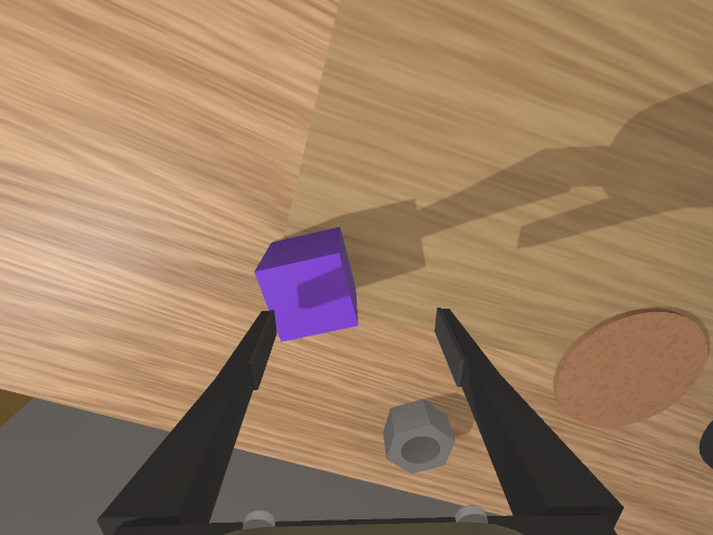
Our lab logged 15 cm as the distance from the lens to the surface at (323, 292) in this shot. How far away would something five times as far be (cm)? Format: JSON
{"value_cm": 75}

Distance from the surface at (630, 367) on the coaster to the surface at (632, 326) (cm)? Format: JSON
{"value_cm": 3.3}

